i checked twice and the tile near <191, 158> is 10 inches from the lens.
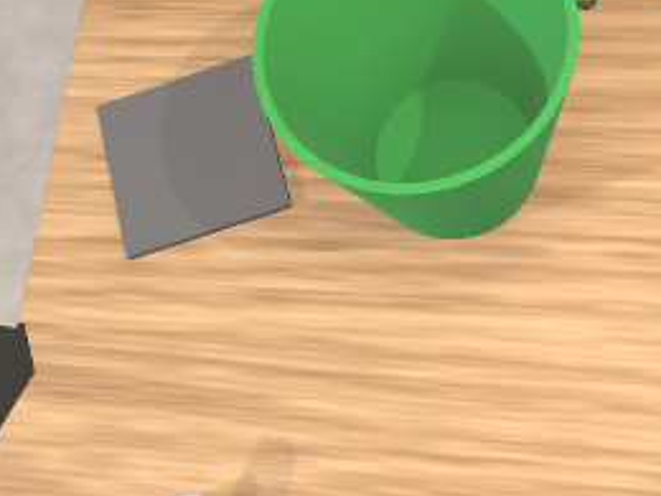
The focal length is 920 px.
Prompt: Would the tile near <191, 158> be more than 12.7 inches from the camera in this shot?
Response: No.

